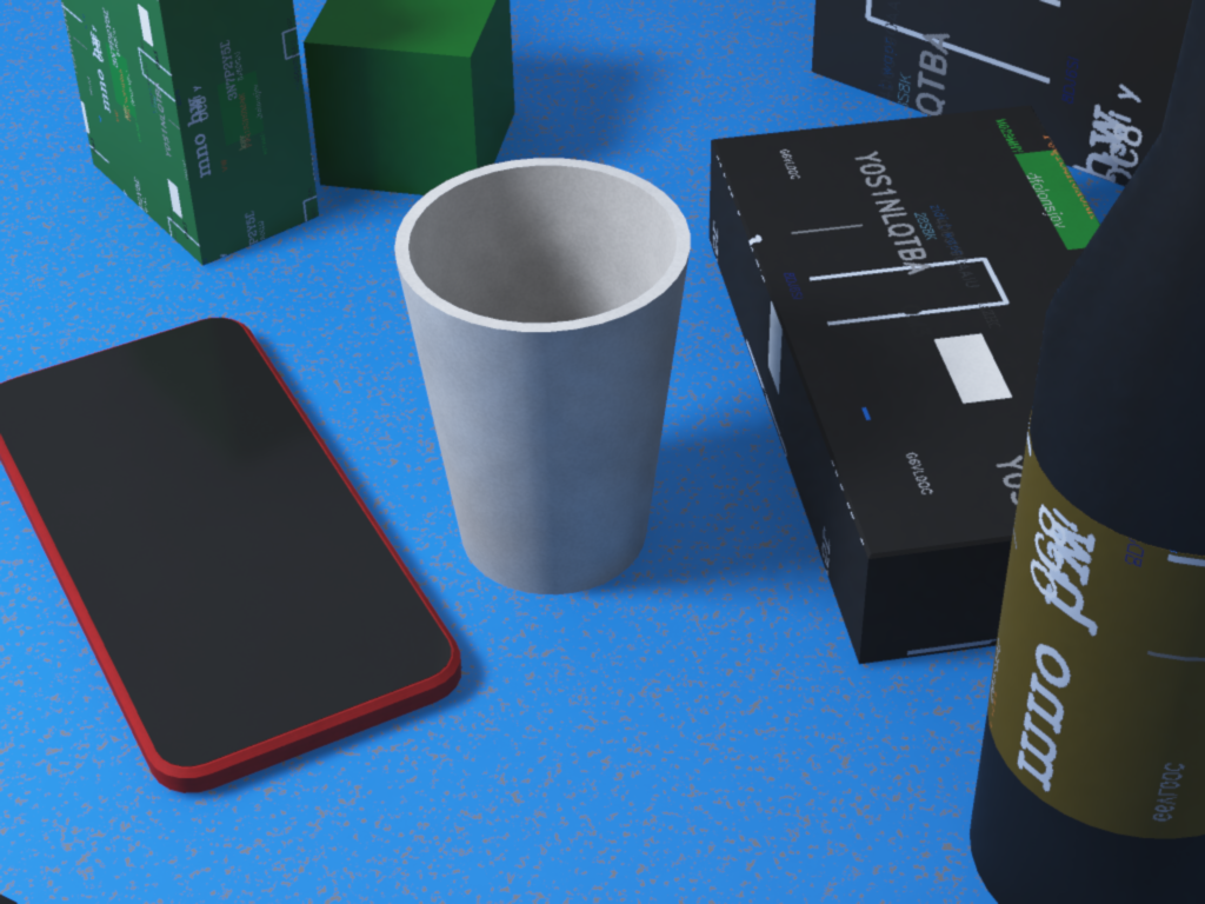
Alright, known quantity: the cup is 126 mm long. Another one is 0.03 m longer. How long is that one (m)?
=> Going by the figure you gave, it's 0.156 m.
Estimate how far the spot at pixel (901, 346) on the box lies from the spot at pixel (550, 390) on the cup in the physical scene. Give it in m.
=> It comes to 0.134 m.
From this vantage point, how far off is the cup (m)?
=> The camera is 0.597 m from the cup.
